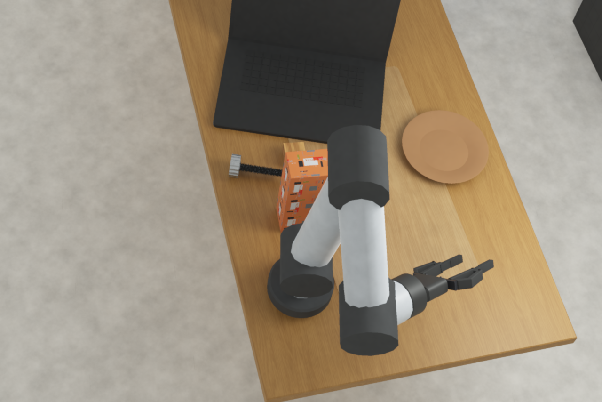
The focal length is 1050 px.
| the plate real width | 18 cm |
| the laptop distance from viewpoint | 230 cm |
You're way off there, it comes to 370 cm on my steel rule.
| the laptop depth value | 370 cm |
